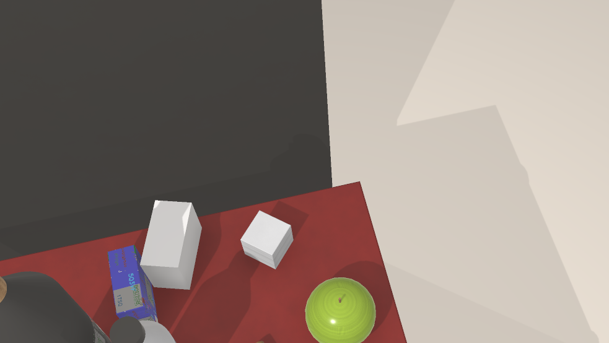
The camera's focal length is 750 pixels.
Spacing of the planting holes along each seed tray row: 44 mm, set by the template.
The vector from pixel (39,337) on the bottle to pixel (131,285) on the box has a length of 206 mm.
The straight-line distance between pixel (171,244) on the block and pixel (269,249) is 114 mm.
